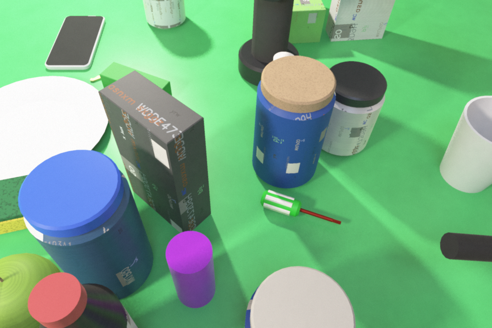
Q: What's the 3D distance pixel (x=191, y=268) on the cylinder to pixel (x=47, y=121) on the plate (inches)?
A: About 13.8 inches.
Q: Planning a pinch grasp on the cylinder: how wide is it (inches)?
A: 1.5 inches
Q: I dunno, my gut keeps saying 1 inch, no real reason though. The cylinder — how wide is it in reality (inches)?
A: My estimate is 1.5 inches.
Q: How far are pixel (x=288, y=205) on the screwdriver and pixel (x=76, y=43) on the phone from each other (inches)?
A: Approximately 18.2 inches.
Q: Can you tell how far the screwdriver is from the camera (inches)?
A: The camera is 17.8 inches from the screwdriver.
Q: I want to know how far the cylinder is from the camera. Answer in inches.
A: Around 13 inches.
